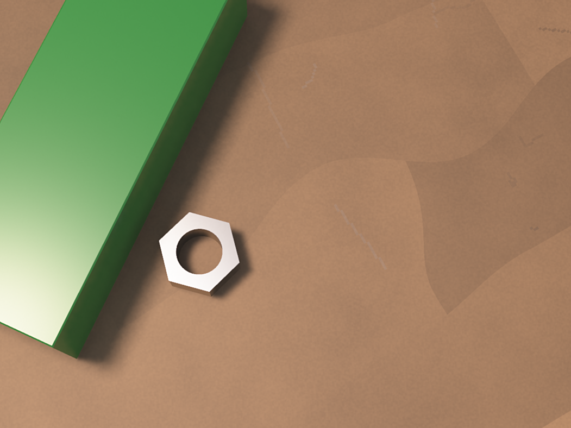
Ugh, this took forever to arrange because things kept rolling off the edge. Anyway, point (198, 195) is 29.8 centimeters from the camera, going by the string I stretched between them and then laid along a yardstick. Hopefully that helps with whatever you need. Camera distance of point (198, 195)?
You said it's 29.8 centimeters.
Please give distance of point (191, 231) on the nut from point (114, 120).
It comes to 3.8 centimeters.
